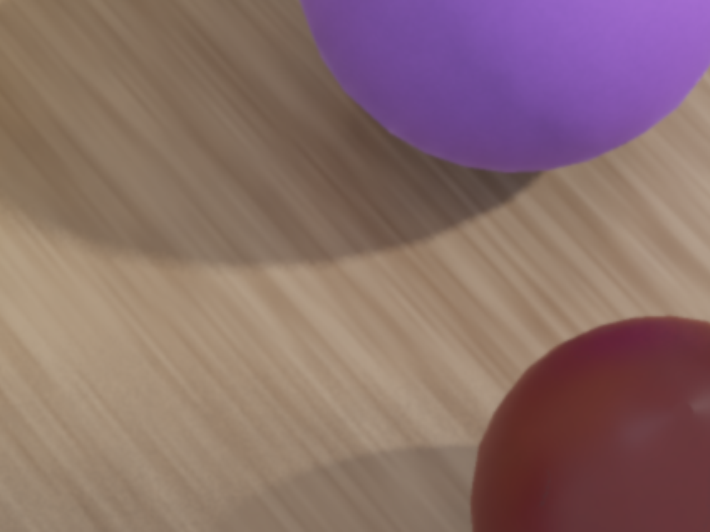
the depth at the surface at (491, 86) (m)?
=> 0.322 metres
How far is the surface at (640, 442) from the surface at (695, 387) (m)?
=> 0.009 metres
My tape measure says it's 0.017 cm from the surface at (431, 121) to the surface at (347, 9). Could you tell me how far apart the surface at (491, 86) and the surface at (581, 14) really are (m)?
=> 0.014 metres
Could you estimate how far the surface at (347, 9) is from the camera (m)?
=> 0.327 metres
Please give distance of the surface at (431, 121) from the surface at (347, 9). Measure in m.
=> It looks closer to 0.017 metres, so I'd double-check that 0.017 cm.
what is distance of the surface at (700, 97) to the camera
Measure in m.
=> 0.365 metres
